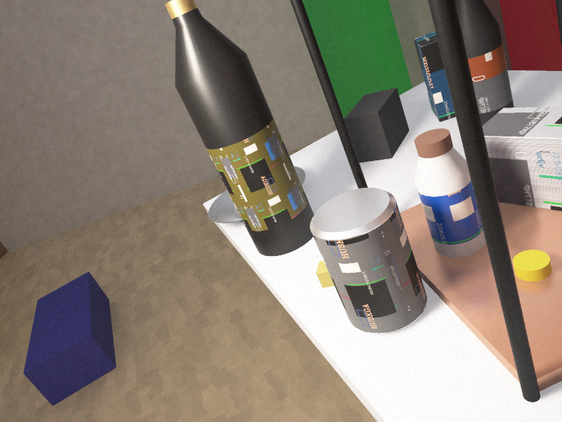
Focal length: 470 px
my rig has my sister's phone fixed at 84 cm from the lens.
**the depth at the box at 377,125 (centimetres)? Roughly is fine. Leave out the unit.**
68

